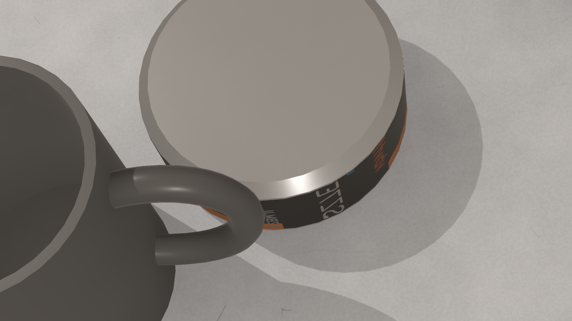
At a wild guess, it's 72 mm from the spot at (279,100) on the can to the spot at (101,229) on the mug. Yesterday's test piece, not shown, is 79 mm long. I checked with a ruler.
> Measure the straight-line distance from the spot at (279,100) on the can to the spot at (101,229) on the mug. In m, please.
Roughly 0.078 m.
